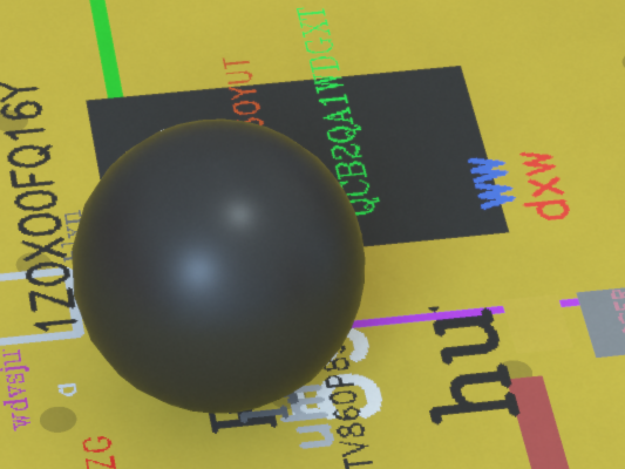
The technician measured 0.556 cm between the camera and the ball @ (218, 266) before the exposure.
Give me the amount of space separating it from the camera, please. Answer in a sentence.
0.556 cm can't be right. It looks like about 0.556m.
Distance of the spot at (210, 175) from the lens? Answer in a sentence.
I'd estimate 0.561m.
